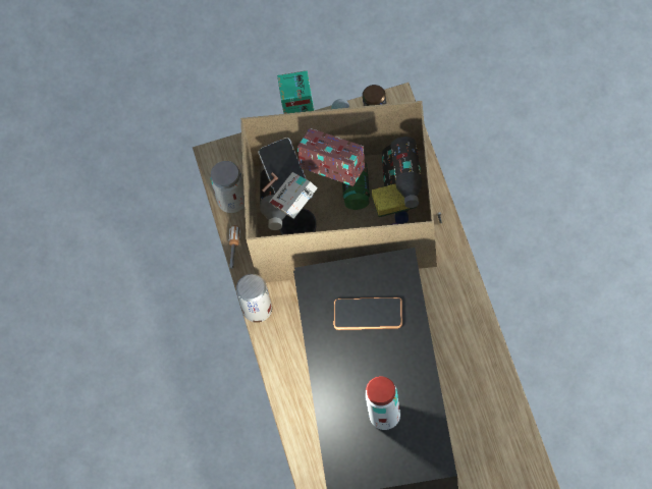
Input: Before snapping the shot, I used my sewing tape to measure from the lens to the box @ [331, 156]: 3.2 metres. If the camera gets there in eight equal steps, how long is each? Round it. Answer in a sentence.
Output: That would be 0.4 metres.
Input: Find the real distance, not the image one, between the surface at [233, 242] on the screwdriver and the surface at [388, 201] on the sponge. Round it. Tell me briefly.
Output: Straight line: 0.3 metres.
